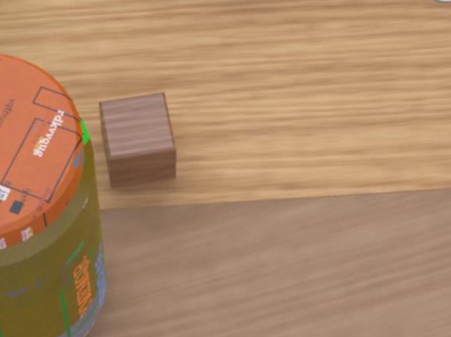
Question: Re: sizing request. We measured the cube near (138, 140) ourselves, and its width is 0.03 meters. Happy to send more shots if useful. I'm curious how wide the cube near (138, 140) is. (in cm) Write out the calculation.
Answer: Real size = 3.0 cm (as stated)
So the width is 3.0 cm.
